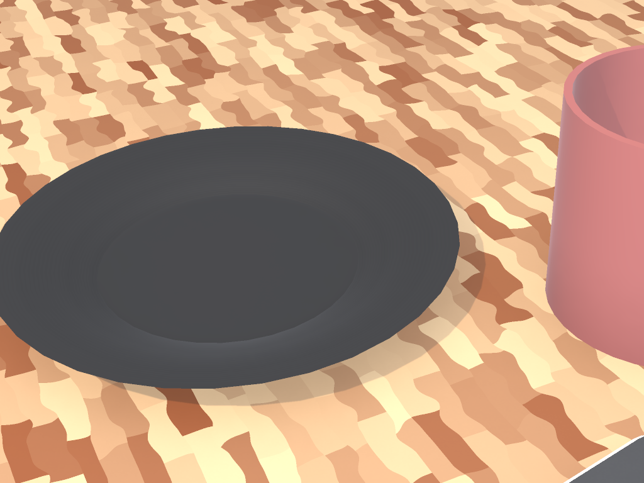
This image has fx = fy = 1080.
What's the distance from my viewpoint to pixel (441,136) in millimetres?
531
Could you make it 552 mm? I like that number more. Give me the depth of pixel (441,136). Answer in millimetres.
531
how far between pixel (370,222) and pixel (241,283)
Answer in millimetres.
63
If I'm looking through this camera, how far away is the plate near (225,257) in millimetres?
443
